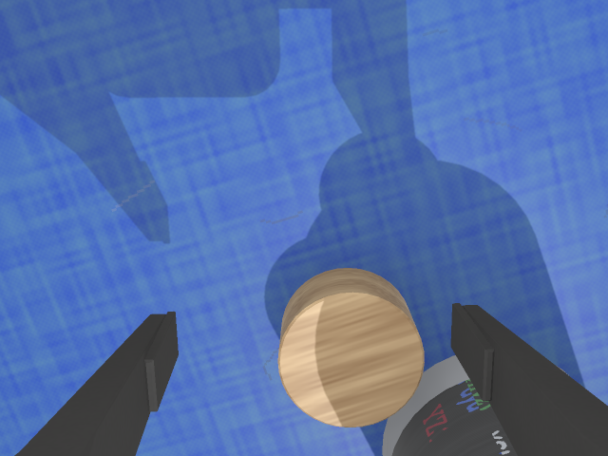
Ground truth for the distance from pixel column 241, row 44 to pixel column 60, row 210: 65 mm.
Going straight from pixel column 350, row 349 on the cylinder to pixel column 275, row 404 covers 39 mm.
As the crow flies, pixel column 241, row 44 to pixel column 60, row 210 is 65 mm.
